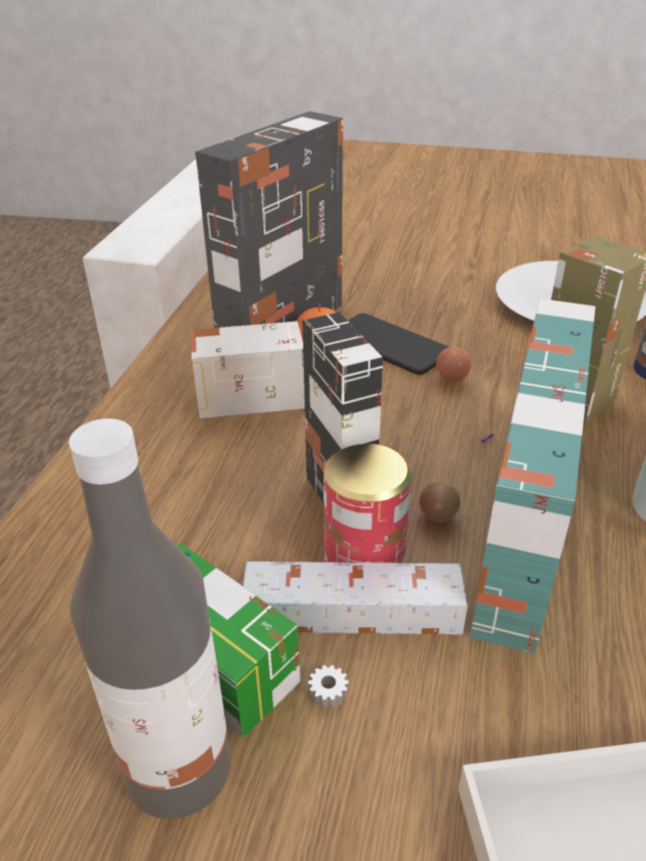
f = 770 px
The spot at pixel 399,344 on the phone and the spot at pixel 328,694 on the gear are 52.9 centimetres apart.
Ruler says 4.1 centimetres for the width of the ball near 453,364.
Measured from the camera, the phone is 100.3 centimetres away.
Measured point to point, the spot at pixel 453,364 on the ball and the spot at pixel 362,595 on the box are 38 centimetres apart.
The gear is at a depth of 58.7 centimetres.
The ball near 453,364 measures 4.1 centimetres across.
